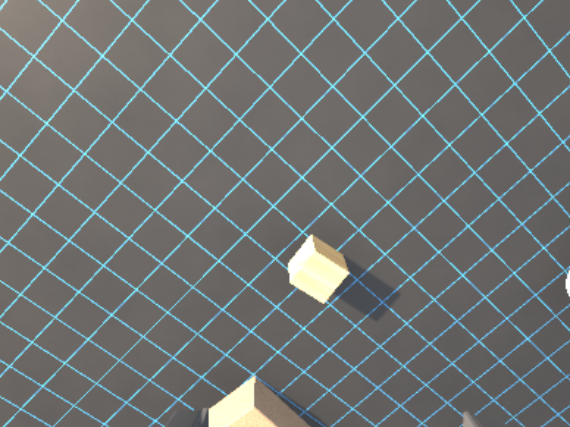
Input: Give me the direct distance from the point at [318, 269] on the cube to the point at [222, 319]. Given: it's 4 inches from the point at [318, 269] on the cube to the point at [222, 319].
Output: 4 inches
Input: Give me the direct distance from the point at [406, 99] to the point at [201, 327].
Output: roughly 9.7 inches
